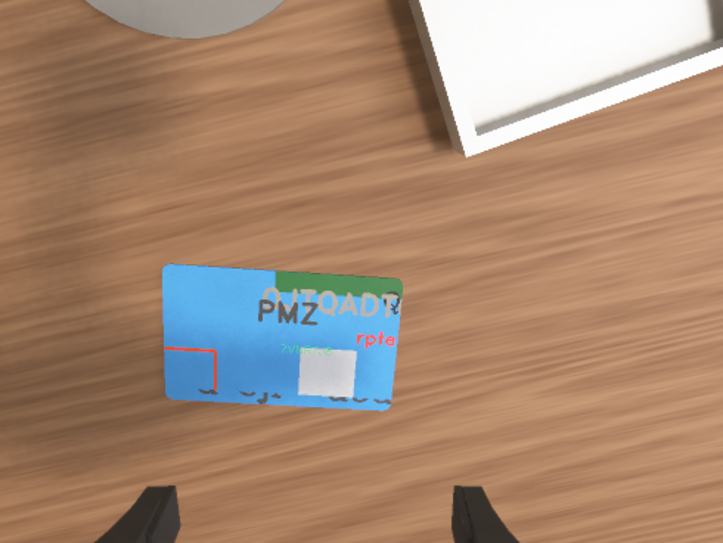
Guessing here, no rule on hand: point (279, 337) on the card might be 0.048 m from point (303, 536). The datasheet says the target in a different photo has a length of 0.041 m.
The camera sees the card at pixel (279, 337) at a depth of 0.212 m.
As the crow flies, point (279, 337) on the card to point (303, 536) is 0.092 m.
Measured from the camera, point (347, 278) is 0.206 m away.
